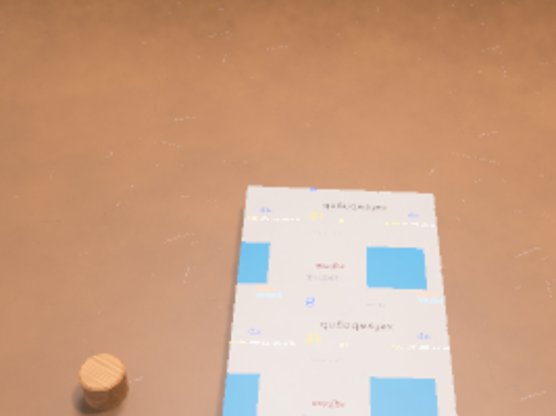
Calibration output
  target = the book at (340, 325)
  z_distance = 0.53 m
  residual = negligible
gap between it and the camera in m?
0.53 m
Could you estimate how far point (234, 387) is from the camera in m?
0.5 m
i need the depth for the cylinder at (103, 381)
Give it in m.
0.5 m
